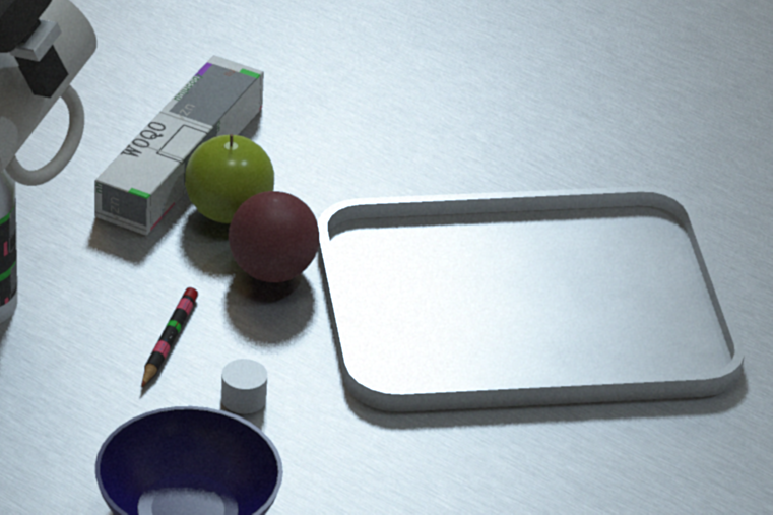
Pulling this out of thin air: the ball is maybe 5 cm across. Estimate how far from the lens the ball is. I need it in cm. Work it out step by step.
True size: about 6.5 cm
Opposite edges: (229, 236), (319, 236)
Apparent size = 319 - 229 = 90 px
Focal length: about 3170 px
Depth = focal length * true size / apparent size = 3170 * 6.5 / 90 = 228.9 cm
